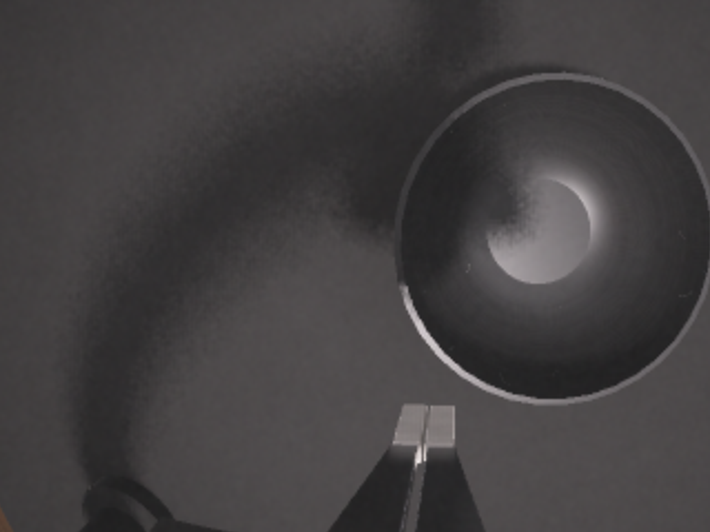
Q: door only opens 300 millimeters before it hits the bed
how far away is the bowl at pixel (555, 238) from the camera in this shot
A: 251 millimeters
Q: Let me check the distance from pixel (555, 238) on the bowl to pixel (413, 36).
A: 138 millimeters
